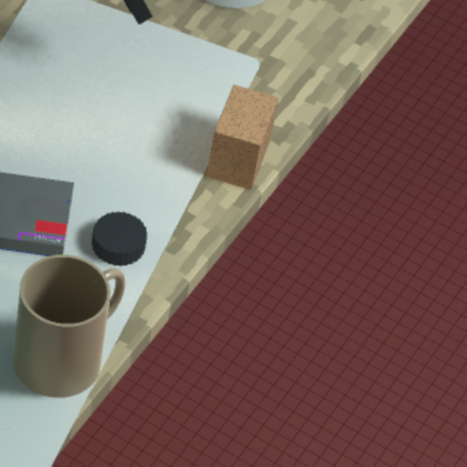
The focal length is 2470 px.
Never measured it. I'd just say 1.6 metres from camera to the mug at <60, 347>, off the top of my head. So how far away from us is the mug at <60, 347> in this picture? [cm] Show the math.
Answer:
Real size ~ 13.6 cm
Edges: (40, 393), (81, 258)
Apparent size = sqrt((81 - 40)**2 + (393 - 258)**2) = 141 px
Distance = focal length * real size / apparent size = 2470 * 13.6 / 141 = 238.2 cm
